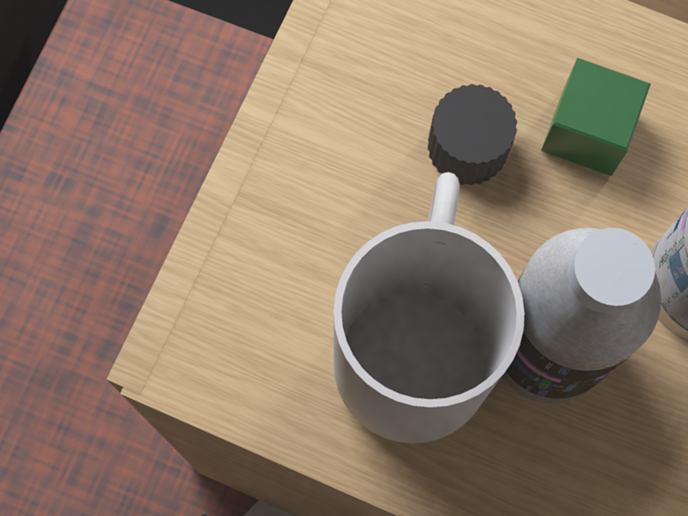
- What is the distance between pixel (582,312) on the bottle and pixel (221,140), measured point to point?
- About 581 mm.
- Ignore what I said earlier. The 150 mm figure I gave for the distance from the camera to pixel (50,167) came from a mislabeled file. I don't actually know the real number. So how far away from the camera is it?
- About 1003 mm.
